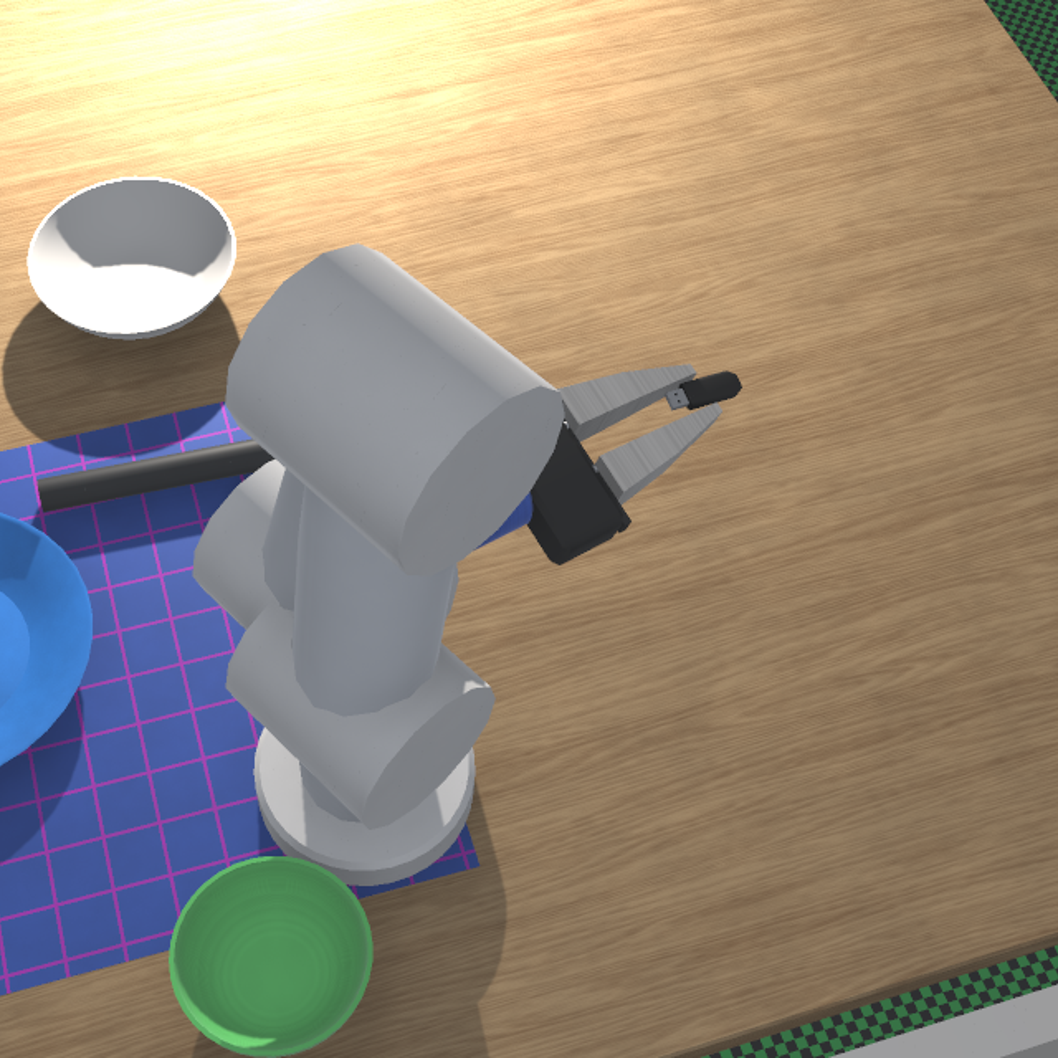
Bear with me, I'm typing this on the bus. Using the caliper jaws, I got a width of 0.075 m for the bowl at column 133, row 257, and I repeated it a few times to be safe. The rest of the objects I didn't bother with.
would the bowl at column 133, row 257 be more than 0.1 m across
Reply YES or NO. NO.
